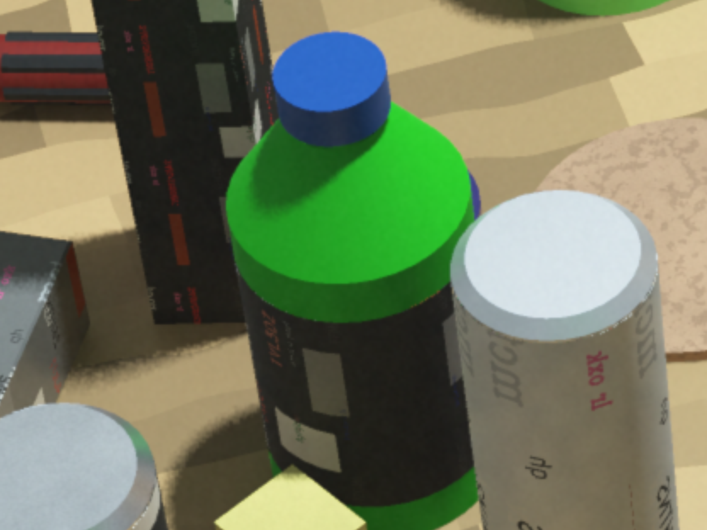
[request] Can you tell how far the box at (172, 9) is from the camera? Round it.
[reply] Approximately 125 cm.
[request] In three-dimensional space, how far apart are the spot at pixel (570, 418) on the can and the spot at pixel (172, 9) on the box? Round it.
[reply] Approximately 17 cm.
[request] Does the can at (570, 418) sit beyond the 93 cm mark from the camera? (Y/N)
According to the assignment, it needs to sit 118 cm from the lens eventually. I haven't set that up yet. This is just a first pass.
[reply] Y.
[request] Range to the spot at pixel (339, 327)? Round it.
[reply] Approximately 122 cm.
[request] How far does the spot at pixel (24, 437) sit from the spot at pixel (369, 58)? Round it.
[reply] Approximately 14 cm.
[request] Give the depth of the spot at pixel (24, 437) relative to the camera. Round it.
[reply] Approximately 114 cm.
